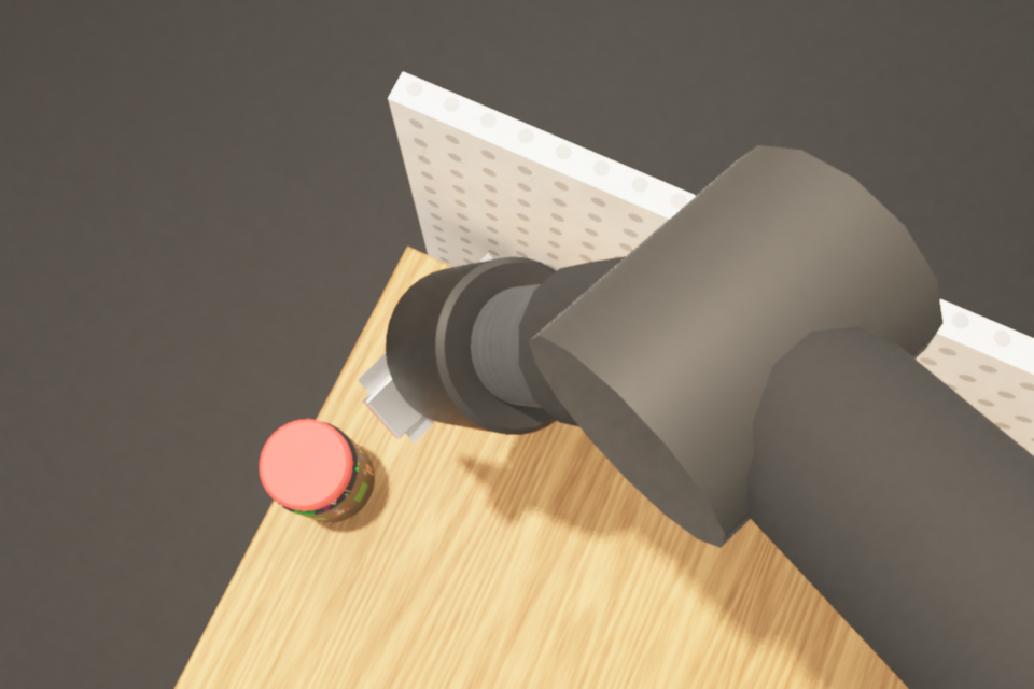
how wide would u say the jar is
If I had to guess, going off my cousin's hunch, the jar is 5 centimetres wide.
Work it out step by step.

Depth ~ 56.4 cm
Endpoints: (303, 515), (332, 424)
Size in pixels = sqrt((332 - 303)**2 + (515 - 424)**2) = 96 px
Focal length ~ 910 px
True size = depth * size in pixels / focal length = 56.4 * 96 / 910 = 5.9 cm
